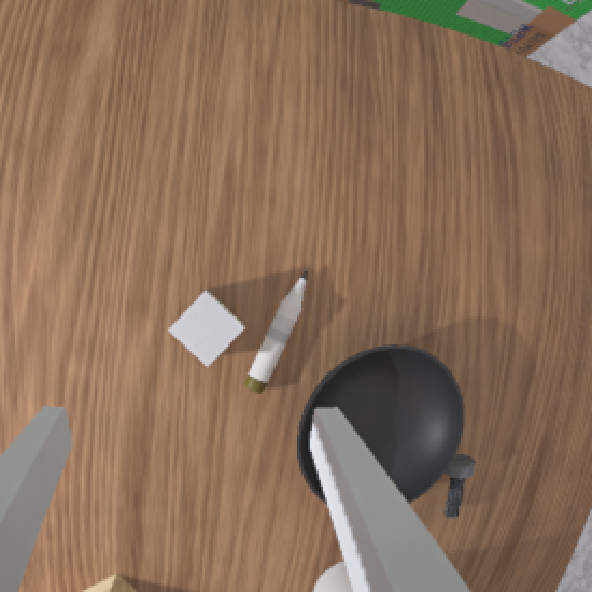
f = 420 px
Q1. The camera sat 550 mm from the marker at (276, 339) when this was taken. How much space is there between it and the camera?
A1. The distance between the lens and the marker at (276, 339) is 550 mm.

